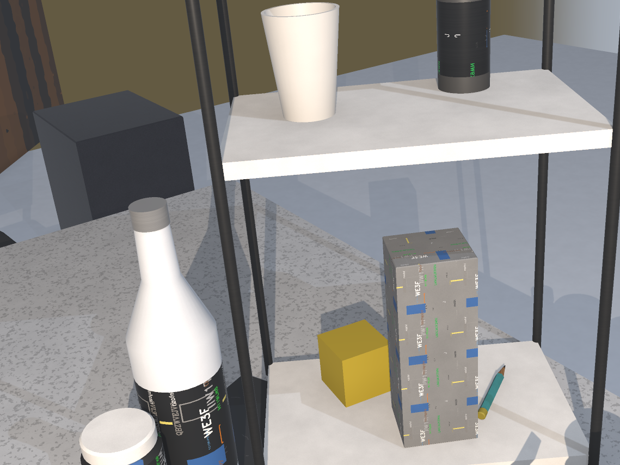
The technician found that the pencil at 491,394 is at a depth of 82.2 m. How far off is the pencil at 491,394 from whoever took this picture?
That 82.2 m doesn't fit this picture. I'd estimate 82.2cm.
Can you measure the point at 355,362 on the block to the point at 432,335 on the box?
around 12.5cm
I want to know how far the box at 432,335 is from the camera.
around 72.2cm
